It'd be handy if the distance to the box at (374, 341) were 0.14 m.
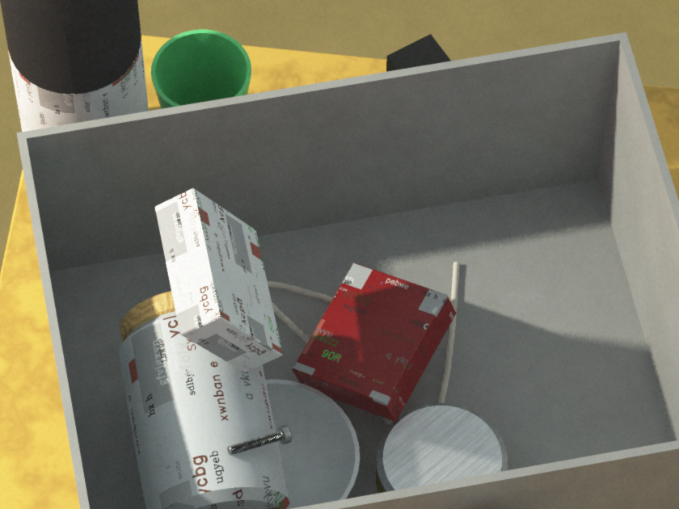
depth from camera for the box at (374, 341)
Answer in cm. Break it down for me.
Actual span ≈ 7.7 cm
Endpoints: (325, 311), (425, 367)
Span in pixels = √((425 - 325)² + (367 - 311)²) = 115 px
Focal length ≈ 2750 px
Depth = focal length · actual span / span in pixels = 2750 · 7.7 / 115 = 184.1 cm
